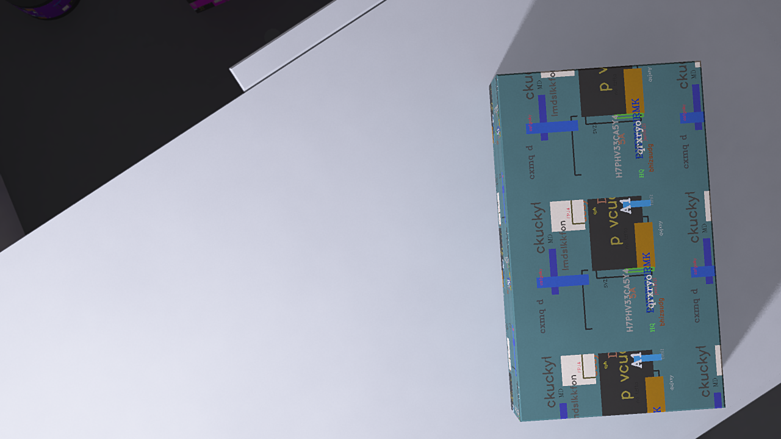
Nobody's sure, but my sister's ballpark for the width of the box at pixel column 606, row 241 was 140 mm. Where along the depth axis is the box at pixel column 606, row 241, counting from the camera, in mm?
837 millimeters
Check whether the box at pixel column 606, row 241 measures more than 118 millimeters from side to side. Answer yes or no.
No
